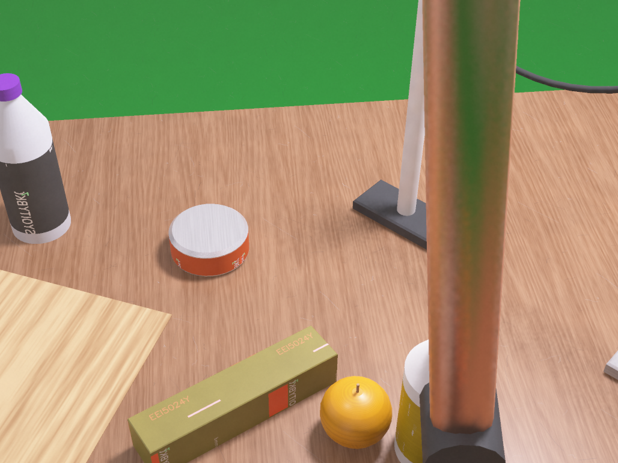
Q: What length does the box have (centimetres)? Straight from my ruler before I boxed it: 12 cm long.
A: 12
